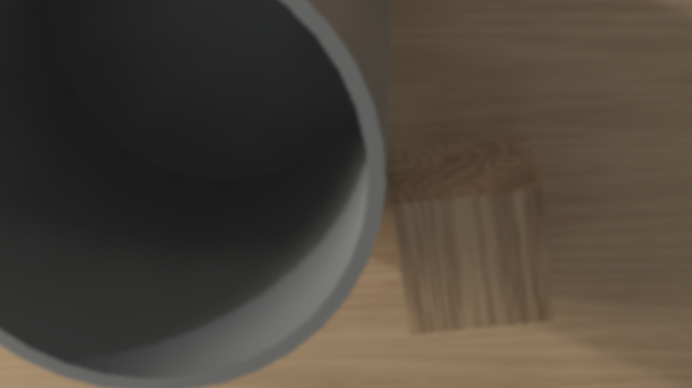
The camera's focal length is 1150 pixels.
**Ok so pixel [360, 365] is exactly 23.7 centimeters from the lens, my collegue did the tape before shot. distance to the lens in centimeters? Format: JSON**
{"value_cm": 23.7}

